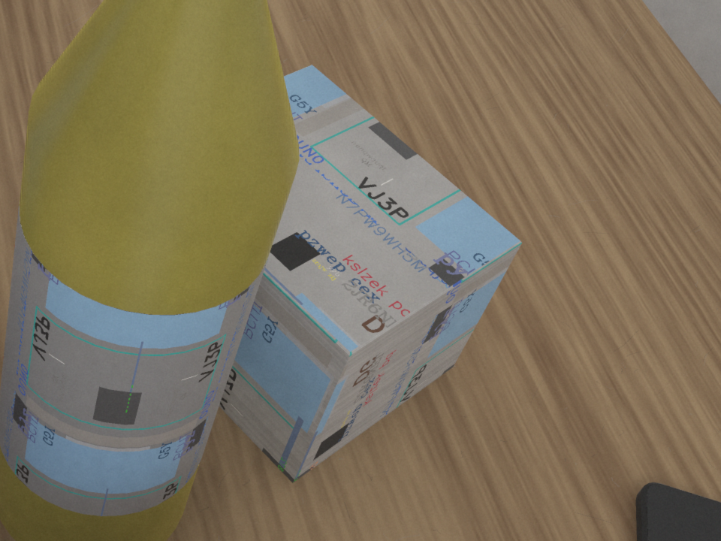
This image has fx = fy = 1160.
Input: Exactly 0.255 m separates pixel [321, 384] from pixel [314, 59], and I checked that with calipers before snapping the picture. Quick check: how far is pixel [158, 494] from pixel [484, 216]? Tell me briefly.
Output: Straight line: 0.156 m.
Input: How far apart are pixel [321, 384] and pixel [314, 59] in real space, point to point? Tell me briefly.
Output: I get 0.255 m.
